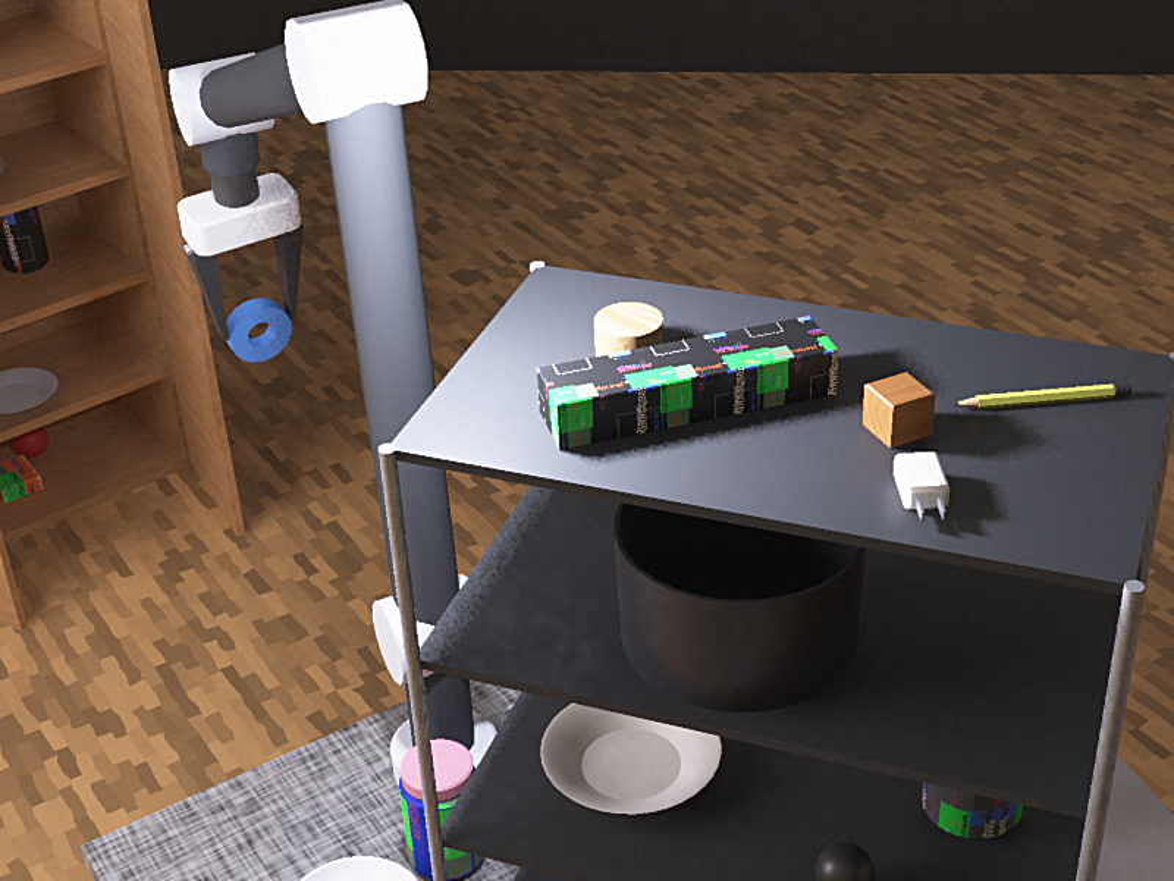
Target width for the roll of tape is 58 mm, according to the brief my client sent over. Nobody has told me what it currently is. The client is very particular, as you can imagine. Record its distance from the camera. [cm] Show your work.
True size ≈ 6.9 cm
Edges: (229, 344), (286, 315)
Size in the image = √((286 − 229)² + (344 − 315)²) = 64 px
Focal length ≈ 1770 px
Distance = focal length × true size ÷ size in the image = 1770 × 6.9 ÷ 64 = 190.8 cm
